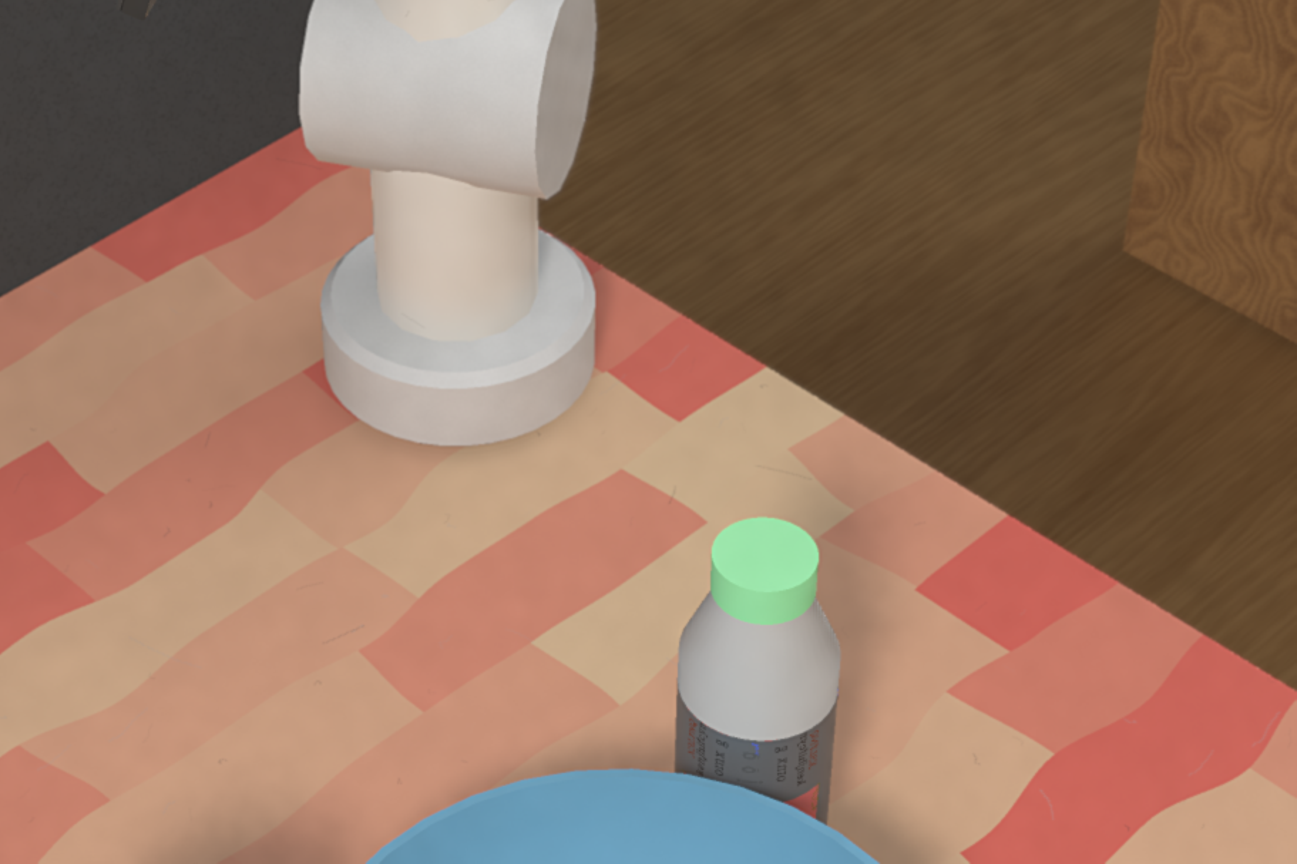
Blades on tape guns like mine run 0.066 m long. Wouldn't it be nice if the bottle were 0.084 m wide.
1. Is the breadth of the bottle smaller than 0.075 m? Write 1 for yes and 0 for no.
1
